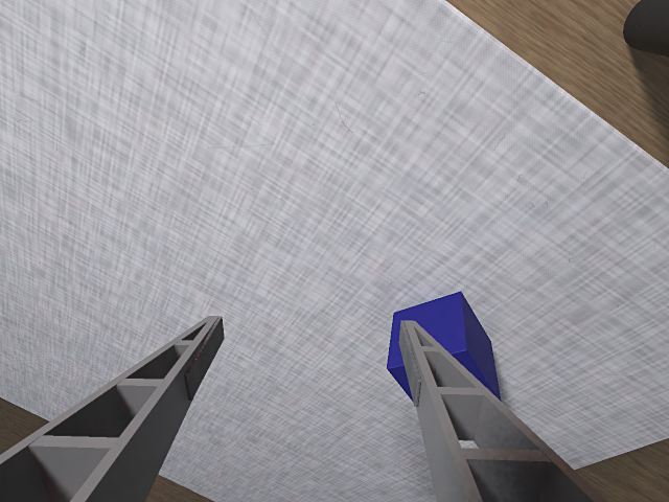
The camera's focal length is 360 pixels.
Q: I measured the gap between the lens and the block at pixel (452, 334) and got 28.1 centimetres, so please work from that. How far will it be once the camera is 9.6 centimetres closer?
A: 18.5 centimetres
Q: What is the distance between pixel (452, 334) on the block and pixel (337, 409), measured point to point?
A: Roughly 24.2 centimetres
